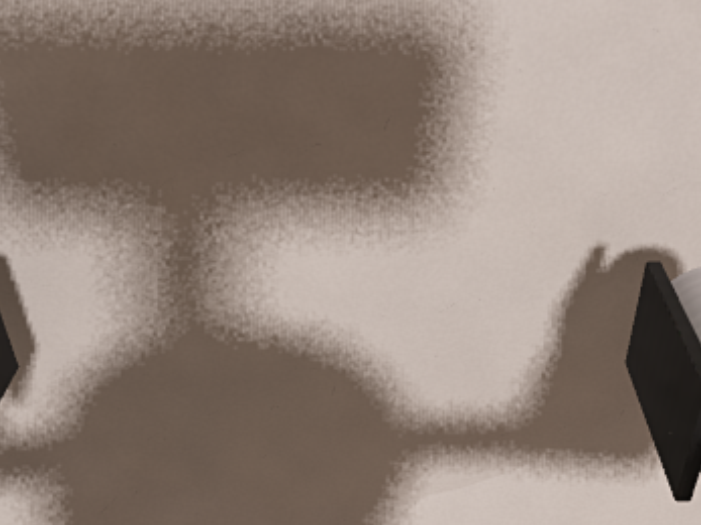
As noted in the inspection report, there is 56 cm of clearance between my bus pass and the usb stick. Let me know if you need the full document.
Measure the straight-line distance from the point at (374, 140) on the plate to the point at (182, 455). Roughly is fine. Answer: Approximately 8 cm.
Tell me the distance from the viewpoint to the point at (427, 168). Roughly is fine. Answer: It's about 12 cm away.
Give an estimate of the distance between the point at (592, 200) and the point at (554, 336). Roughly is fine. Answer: 3 cm
